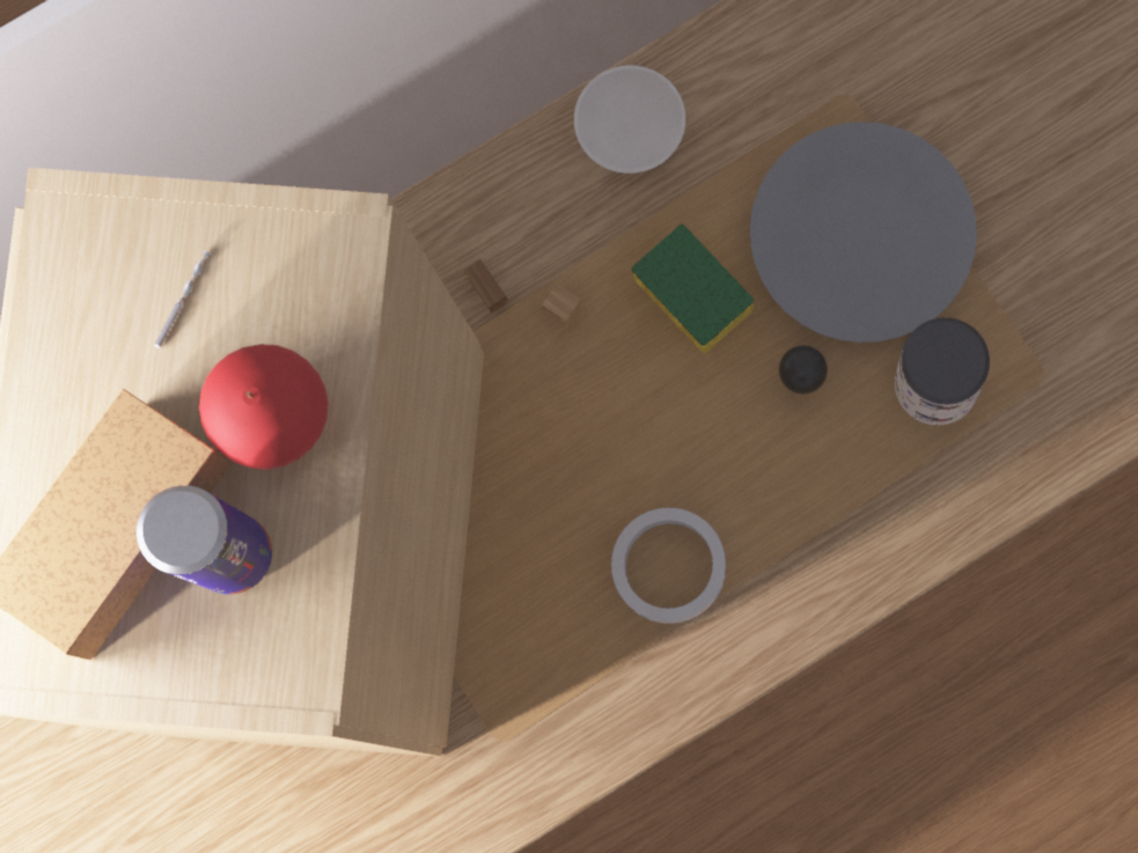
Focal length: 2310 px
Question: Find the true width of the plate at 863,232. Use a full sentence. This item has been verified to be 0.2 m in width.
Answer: The width of the plate at 863,232 is 0.2 m.

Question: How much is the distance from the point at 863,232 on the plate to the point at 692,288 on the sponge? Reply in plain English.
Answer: Straight-line distance, the point at 863,232 on the plate to the point at 692,288 on the sponge: 0.17 m.

